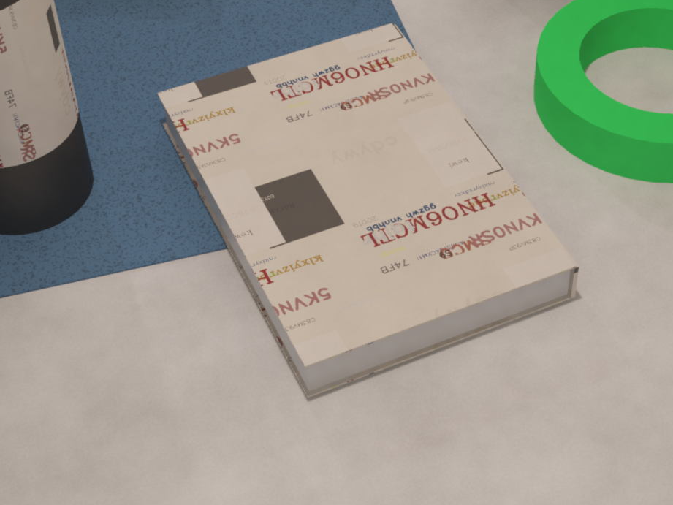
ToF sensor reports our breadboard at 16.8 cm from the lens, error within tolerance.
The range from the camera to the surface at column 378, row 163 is 59.8 cm.
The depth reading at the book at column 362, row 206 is 58.1 cm.
